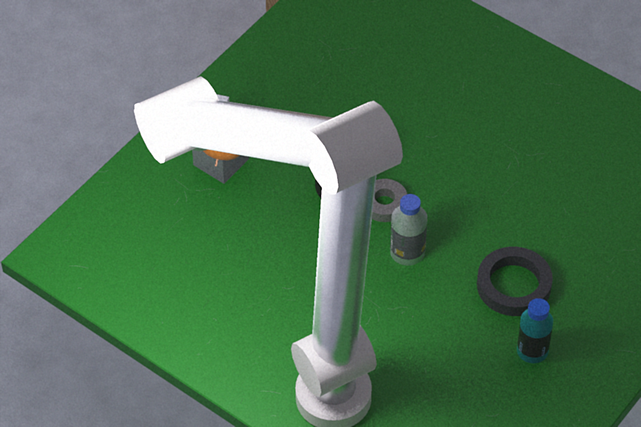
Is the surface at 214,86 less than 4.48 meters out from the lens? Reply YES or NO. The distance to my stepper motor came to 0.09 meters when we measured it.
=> YES.
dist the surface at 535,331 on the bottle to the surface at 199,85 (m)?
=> 0.65 meters.
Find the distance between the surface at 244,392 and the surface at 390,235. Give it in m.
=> 0.34 meters.
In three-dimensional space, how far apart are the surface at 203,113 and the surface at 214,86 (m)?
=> 0.76 meters.
